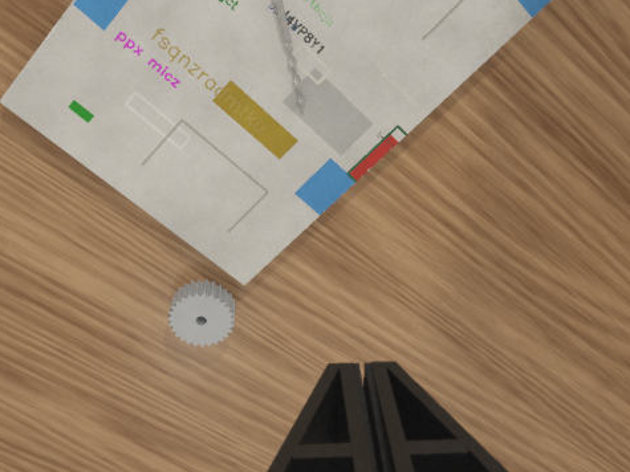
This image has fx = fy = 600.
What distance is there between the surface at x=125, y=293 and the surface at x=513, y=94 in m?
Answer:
0.249
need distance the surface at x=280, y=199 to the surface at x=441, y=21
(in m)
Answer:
0.12
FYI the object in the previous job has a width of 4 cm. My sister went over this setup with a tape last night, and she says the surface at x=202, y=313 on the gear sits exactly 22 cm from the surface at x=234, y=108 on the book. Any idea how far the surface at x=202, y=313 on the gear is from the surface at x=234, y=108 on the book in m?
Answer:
0.22
